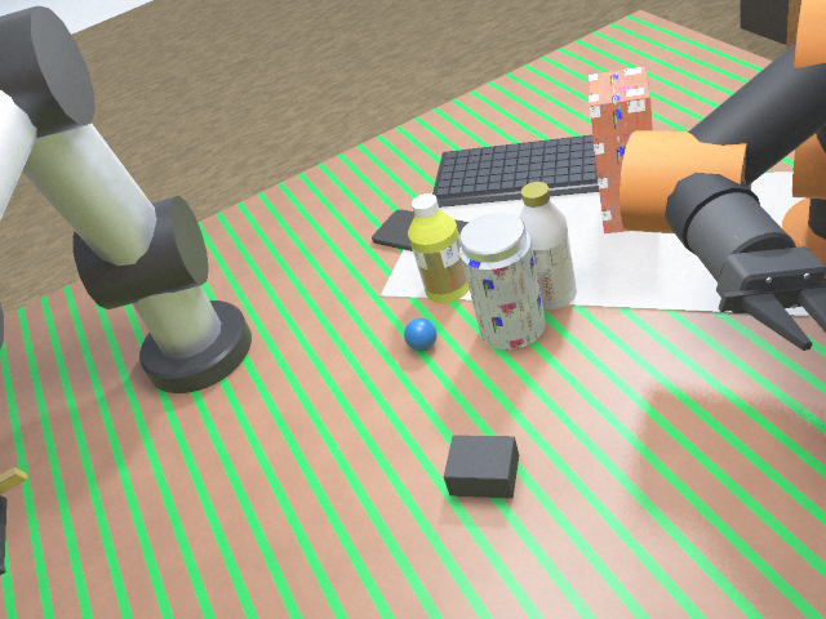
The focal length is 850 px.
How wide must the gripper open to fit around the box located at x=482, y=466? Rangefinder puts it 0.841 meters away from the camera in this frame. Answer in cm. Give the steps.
Distance from the camera = 84.1 cm (from the question)
Edges: (445, 466), (516, 466)
Span in the image = 516 - 445 = 71 px
True span = distance from the camera × span in the image / focal length = 84.1 × 71 / 850 = 7.0 cm
